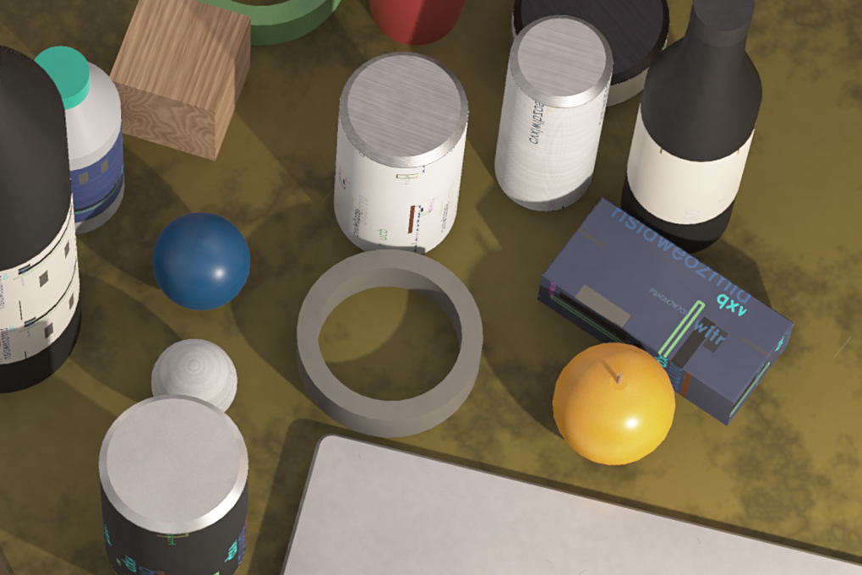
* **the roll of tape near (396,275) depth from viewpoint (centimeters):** 218
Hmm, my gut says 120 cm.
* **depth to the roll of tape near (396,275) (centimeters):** 218
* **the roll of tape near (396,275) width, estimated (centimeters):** 10
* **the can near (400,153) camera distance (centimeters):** 209
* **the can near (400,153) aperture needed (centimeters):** 6
